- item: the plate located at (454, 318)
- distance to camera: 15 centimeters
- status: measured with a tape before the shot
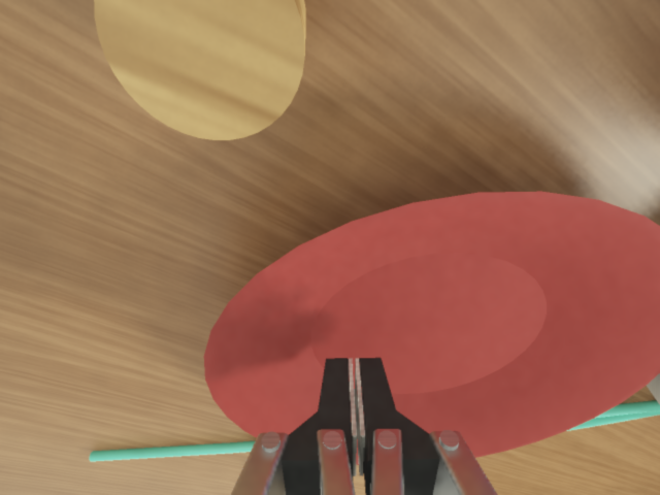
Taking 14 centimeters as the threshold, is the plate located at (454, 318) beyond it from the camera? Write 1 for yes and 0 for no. 1
